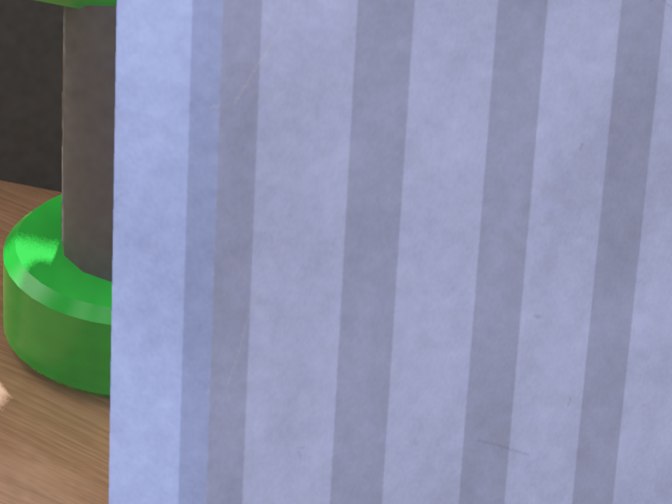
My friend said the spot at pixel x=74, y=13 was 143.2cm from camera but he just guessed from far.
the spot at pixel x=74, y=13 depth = 110.7cm
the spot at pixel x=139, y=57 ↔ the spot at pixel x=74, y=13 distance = 58.1cm
